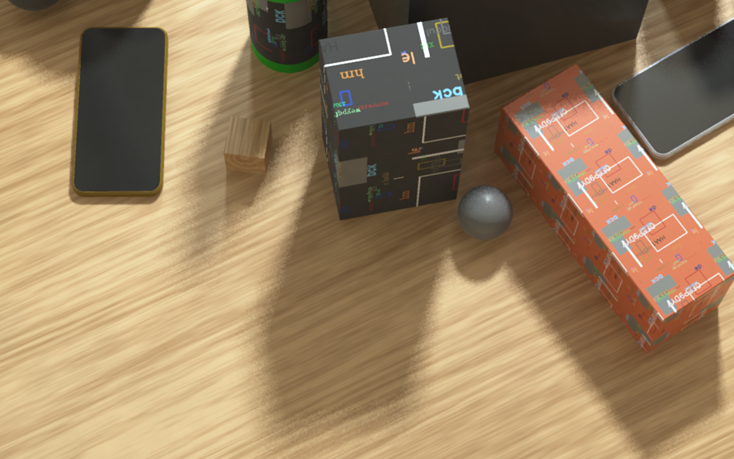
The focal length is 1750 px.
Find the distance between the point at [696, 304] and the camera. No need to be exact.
~128 cm.
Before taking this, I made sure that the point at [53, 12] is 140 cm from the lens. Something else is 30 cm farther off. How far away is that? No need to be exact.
170 cm.
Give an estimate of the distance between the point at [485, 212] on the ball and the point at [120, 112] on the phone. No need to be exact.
~30 cm.
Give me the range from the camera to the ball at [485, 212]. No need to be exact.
~130 cm.
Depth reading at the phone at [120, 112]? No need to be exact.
~136 cm.
